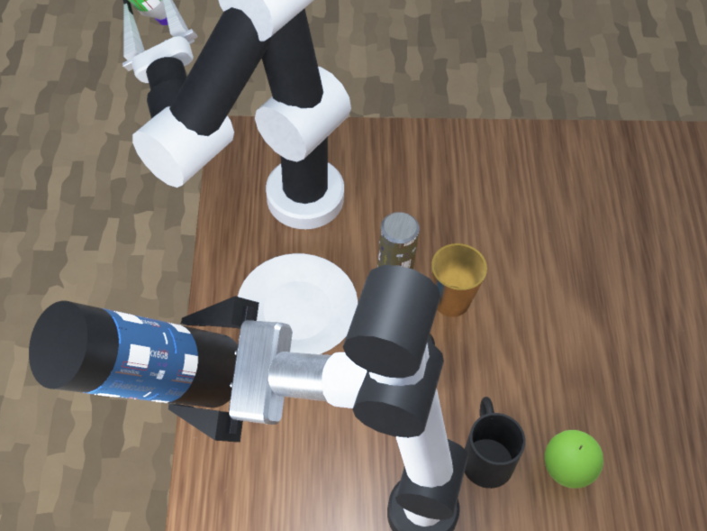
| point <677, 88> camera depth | 255 cm |
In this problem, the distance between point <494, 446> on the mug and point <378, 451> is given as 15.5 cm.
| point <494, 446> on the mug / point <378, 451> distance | 15.5 cm |
